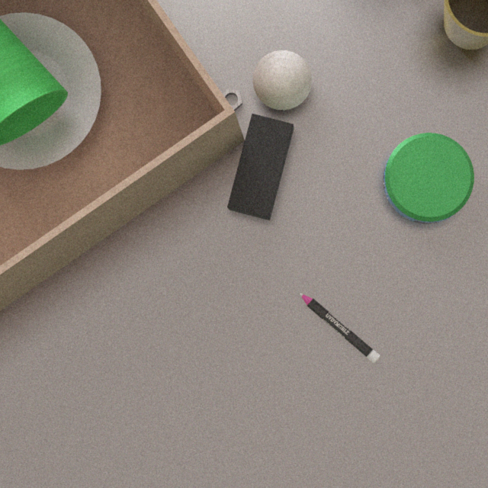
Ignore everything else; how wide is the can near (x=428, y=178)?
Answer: 87 mm wide.
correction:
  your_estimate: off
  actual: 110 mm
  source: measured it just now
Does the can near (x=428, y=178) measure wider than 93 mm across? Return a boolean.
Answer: true
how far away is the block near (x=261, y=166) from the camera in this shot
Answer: The camera is 1496 mm from the block near (x=261, y=166).
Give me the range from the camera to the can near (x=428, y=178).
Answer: The depth is 1491 mm.
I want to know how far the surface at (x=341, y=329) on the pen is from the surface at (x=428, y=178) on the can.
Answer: It comes to 212 mm.
